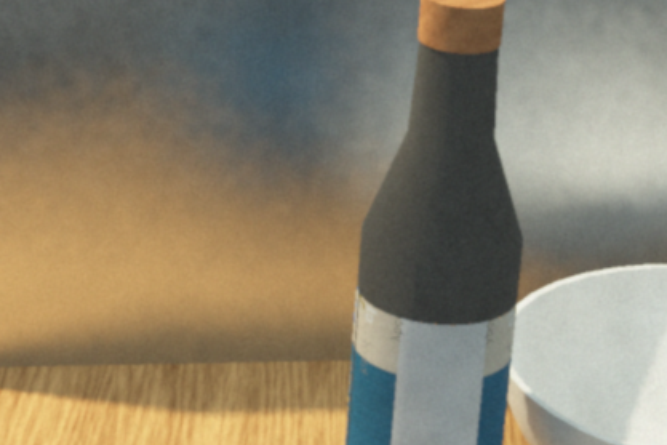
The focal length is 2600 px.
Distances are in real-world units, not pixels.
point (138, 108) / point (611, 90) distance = 0.209 m
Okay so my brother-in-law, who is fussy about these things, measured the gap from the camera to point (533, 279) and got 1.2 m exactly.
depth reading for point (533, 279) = 1.2 m
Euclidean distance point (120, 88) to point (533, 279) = 0.216 m
